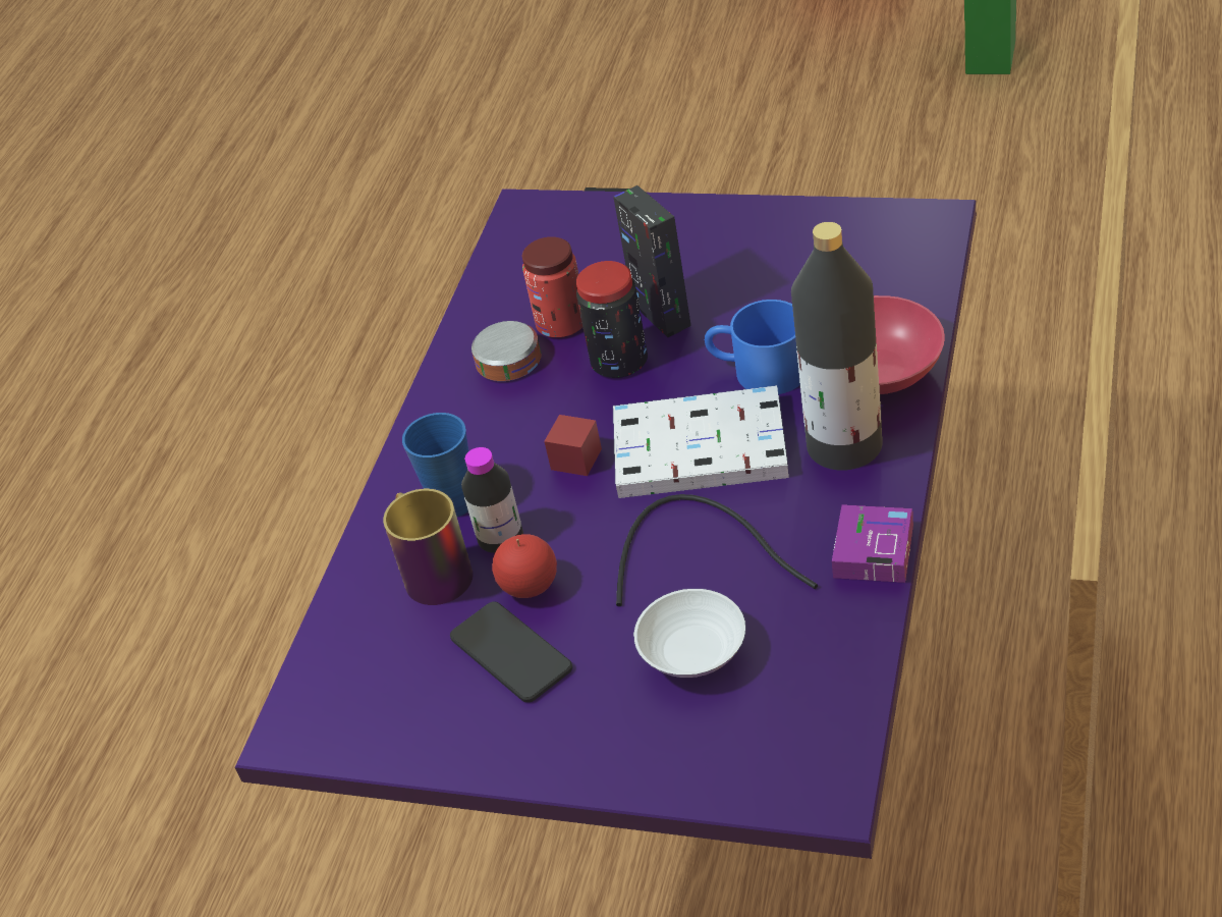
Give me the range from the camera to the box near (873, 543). 1.96 m.
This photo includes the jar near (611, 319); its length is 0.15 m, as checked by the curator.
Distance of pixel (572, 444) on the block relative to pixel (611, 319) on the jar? 0.18 m.
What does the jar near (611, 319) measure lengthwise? 0.15 m.
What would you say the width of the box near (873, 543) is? 0.08 m.
